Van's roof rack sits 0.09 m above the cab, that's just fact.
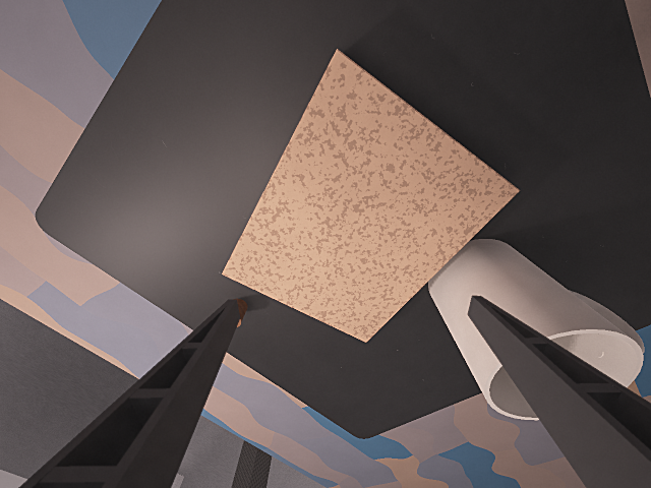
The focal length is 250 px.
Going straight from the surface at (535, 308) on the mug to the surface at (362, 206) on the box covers 0.13 m.
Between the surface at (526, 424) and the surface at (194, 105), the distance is 0.57 m.
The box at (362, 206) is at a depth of 0.19 m.
